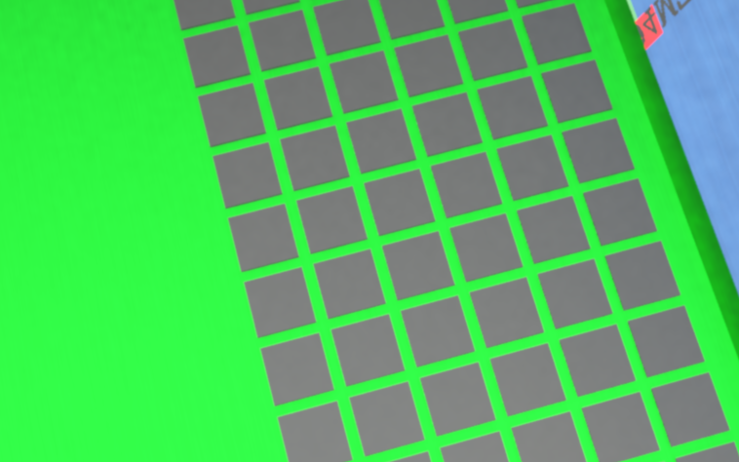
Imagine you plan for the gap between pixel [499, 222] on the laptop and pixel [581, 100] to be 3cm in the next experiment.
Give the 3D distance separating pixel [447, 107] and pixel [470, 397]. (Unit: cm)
A string stretched from pixel [447, 107] to pixel [470, 397] would measure 8cm.

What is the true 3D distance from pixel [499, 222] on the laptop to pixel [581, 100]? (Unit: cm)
Straight-line distance, pixel [499, 222] on the laptop to pixel [581, 100]: 4cm.

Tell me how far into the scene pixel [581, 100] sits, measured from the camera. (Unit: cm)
The depth of pixel [581, 100] is 39cm.

